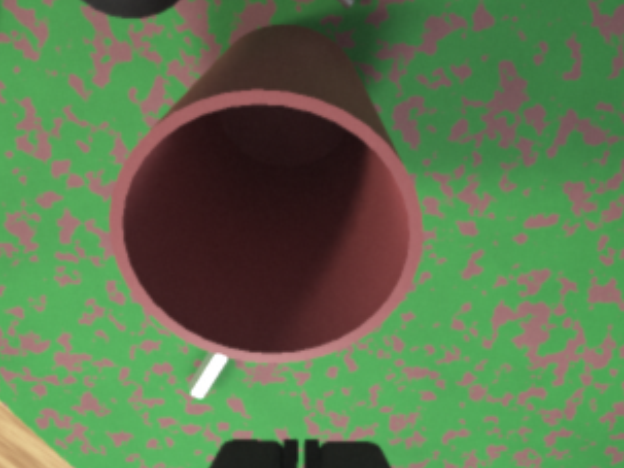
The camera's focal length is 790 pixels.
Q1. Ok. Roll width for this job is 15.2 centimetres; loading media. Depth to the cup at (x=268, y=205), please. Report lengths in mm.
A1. Looks like 241 mm.

